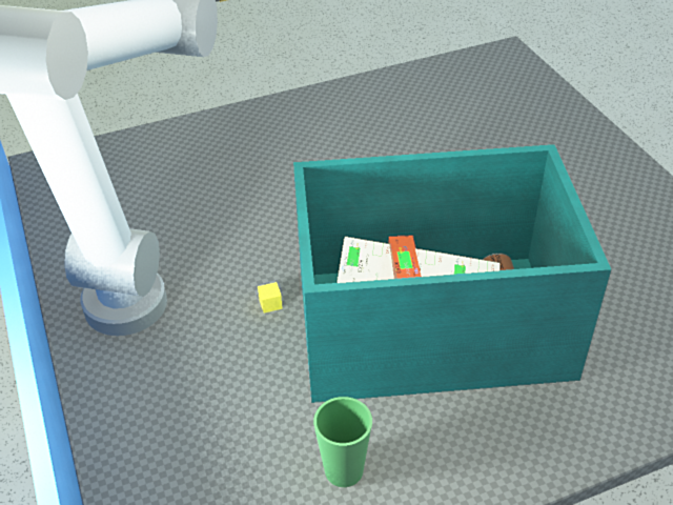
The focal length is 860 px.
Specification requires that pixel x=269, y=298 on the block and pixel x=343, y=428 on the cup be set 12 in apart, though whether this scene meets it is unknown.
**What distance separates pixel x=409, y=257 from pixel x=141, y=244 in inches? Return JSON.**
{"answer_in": 15.2}

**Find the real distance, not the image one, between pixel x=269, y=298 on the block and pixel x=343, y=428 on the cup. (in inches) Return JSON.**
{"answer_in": 11}

